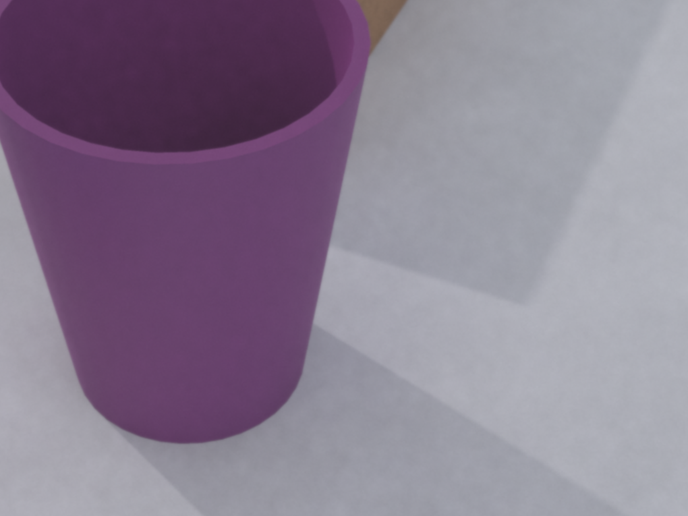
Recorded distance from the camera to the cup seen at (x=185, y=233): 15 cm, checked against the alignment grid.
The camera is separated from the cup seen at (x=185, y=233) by 15 cm.
